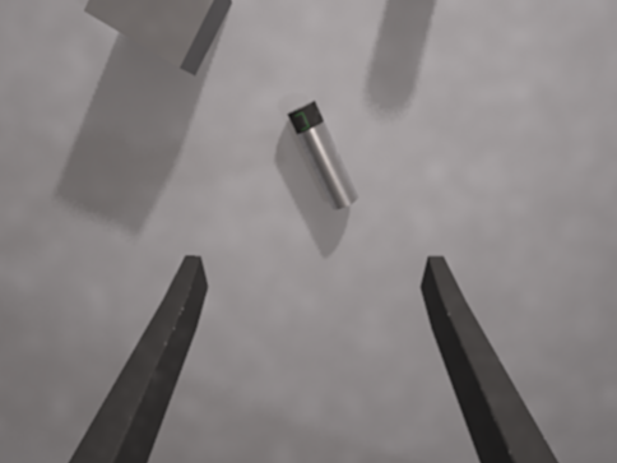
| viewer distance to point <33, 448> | 11.3 in |
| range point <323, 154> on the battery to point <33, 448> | 11.3 in |
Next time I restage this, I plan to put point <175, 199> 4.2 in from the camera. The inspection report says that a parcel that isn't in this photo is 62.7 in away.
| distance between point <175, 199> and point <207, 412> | 6.2 in |
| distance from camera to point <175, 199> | 9.8 in |
